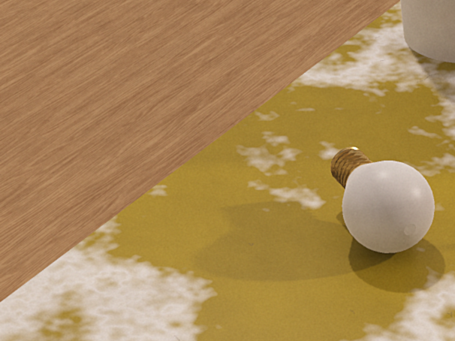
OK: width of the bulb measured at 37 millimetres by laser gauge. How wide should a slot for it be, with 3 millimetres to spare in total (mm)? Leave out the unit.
40

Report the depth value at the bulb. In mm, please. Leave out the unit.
646

